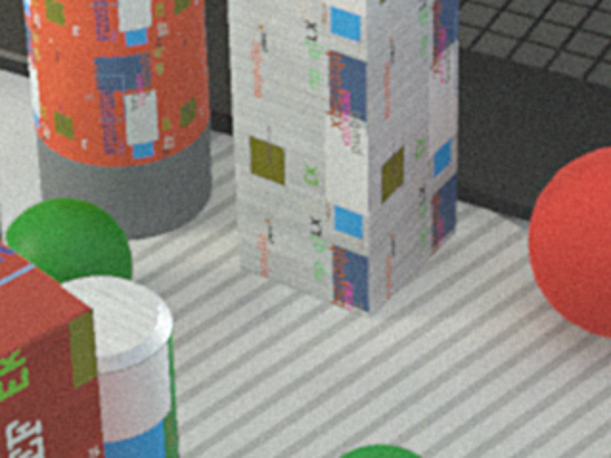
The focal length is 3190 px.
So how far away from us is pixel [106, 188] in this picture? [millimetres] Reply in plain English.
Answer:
Roughly 1362 mm.
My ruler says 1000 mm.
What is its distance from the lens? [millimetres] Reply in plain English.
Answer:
The camera is 1000 mm from pixel [106, 188].
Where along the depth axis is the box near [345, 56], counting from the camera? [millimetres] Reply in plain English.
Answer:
The camera is 924 mm from the box near [345, 56].
